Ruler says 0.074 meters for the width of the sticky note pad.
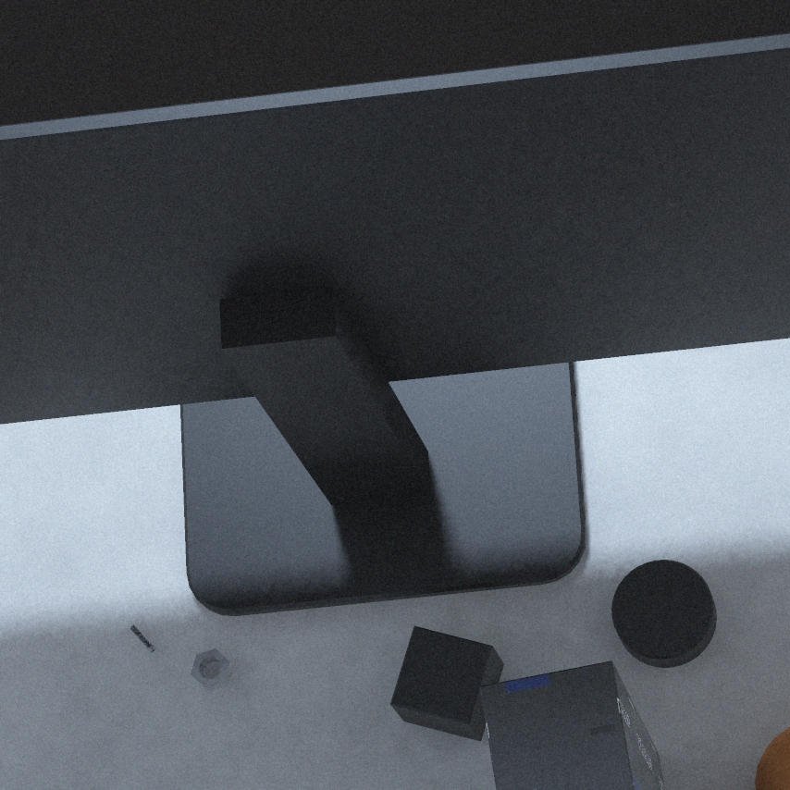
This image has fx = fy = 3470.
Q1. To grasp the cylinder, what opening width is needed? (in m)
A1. 0.05 meters

